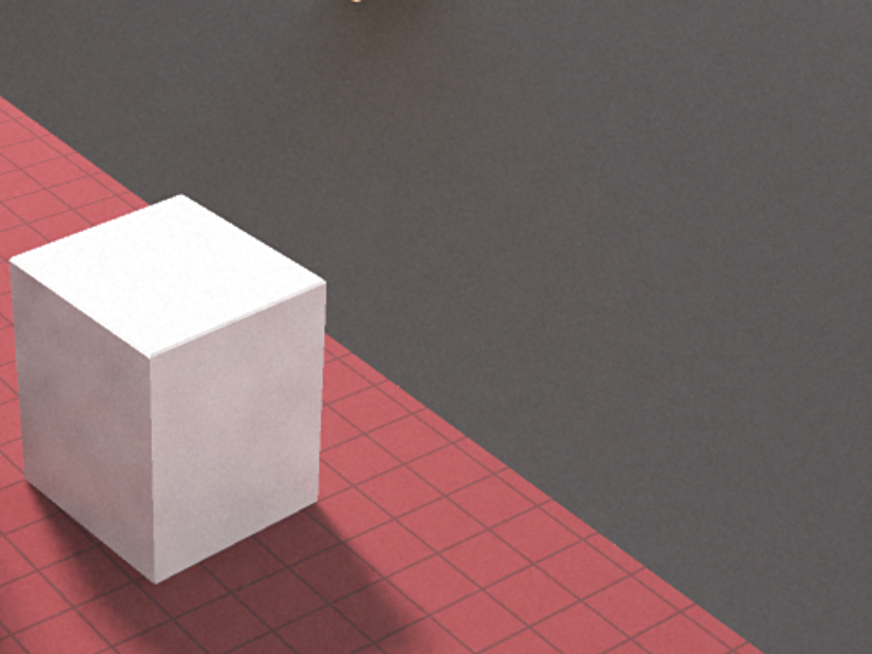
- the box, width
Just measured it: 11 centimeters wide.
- 11 centimeters
